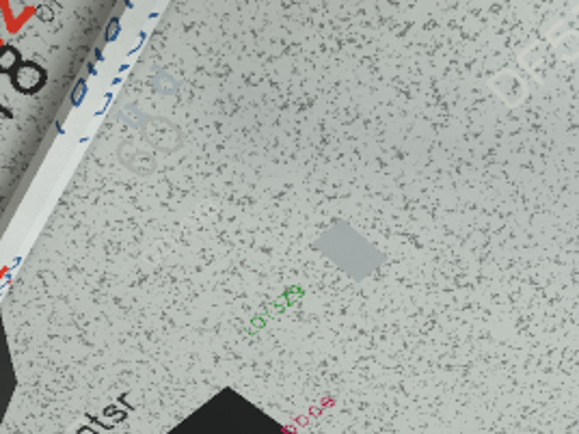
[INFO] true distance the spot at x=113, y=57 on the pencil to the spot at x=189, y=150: 2.8 cm
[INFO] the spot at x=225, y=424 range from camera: 24.6 cm
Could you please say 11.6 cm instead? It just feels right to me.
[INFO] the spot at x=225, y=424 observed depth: 24.6 cm
